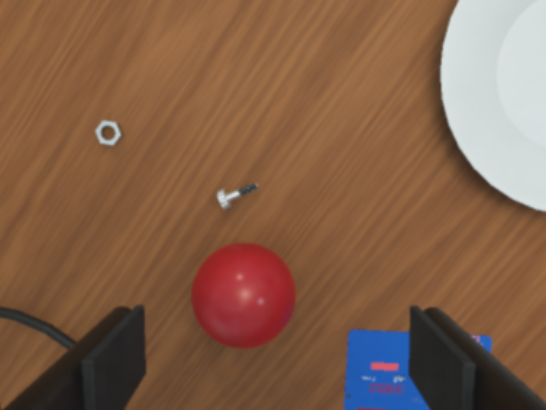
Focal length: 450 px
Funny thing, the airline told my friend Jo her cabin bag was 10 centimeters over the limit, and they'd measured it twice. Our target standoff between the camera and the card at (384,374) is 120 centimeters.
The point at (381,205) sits 27 centimeters from the camera.
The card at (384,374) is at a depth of 28 centimeters.
